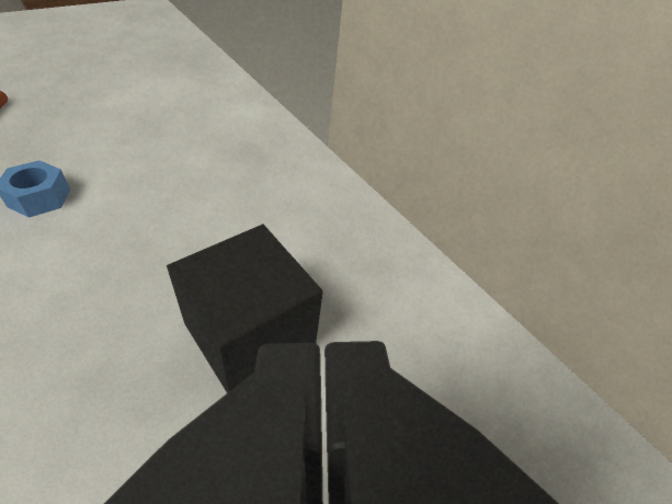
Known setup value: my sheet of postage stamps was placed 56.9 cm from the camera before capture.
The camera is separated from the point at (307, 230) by 22.1 cm.
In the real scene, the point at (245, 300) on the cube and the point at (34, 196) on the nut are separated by 13.9 cm, point to point.
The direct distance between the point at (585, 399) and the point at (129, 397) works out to 18.1 cm.
